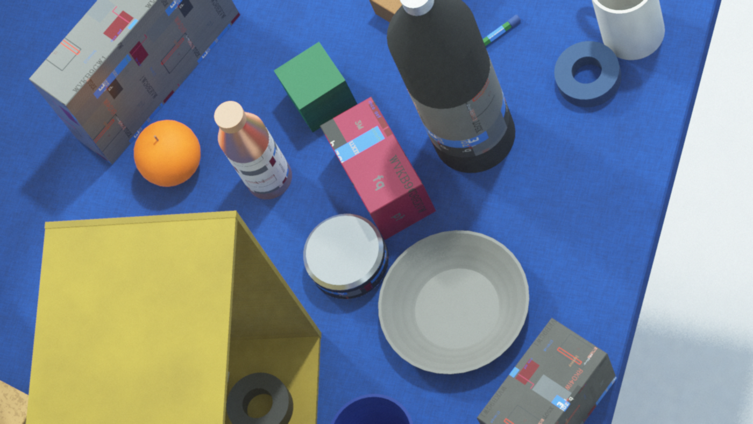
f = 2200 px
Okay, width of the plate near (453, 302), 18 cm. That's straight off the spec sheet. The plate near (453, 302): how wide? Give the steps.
True size: about 18.0 cm (your figure)
There's nothing to calculate: the width is 18.0 cm.
